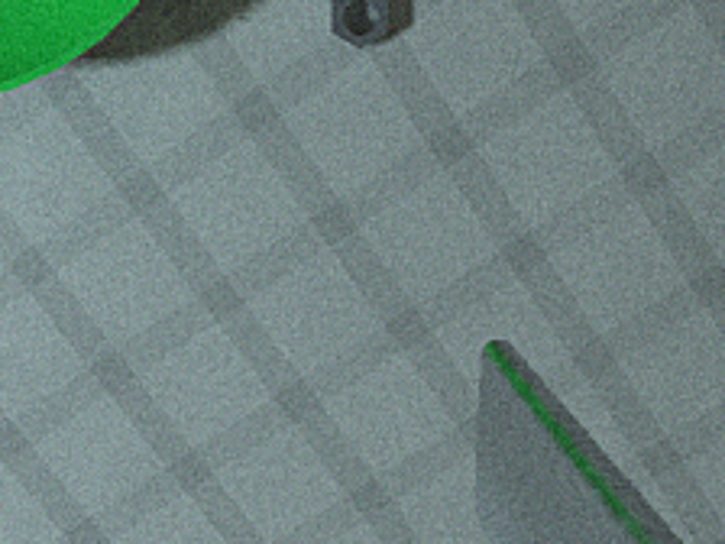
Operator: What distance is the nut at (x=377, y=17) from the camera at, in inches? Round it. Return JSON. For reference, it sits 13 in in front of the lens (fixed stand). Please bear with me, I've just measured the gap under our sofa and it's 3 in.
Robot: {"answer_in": 13}
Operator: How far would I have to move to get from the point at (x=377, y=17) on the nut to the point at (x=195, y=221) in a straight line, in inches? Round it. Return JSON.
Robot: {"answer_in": 4}
